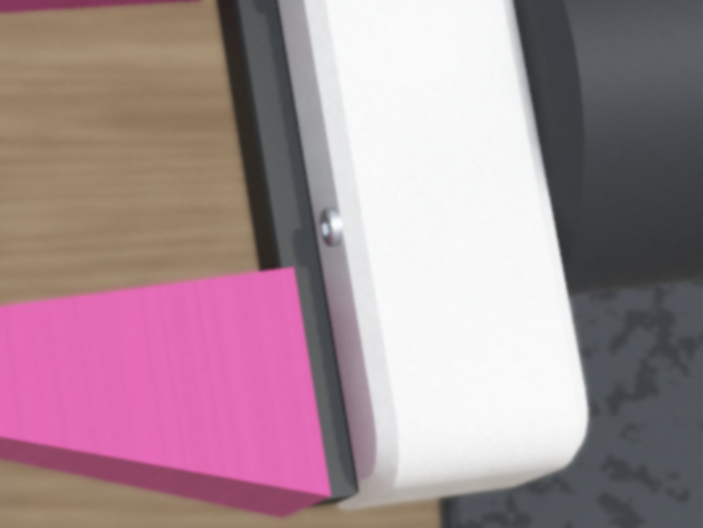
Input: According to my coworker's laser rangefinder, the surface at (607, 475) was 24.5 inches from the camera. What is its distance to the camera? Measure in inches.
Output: 24.5 inches.
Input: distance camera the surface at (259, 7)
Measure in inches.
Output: 13.9 inches.
